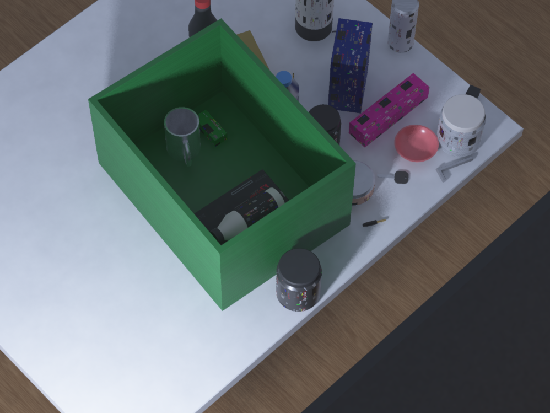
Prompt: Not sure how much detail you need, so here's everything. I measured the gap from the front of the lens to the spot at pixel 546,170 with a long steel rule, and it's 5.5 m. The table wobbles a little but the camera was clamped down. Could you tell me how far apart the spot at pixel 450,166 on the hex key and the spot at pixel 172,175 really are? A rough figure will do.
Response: roughly 0.7 m

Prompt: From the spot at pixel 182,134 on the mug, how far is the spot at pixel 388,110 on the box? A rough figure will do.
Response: roughly 0.5 m

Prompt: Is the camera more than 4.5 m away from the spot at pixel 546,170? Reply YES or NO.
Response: YES

